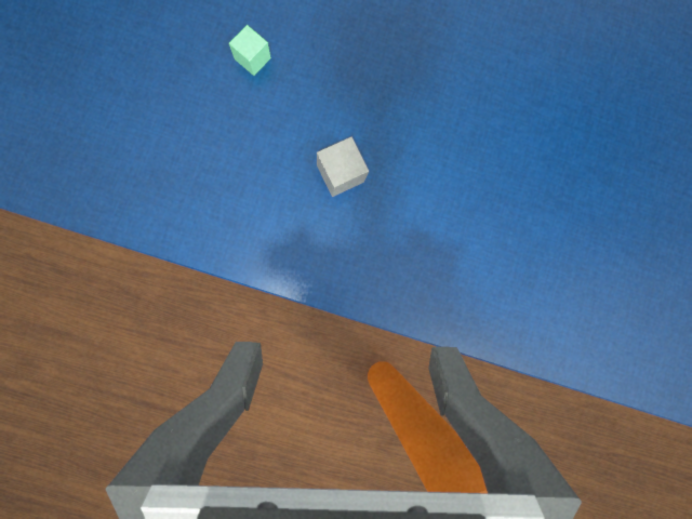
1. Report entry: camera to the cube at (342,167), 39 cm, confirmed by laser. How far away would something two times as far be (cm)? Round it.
78 cm
